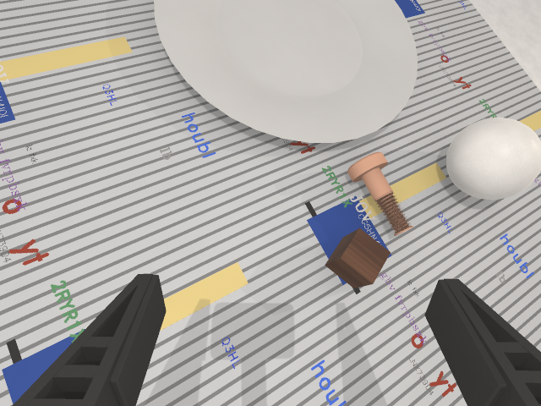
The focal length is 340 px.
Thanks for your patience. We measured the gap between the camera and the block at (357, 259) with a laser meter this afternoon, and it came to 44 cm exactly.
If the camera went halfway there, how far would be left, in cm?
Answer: 22 centimetres.
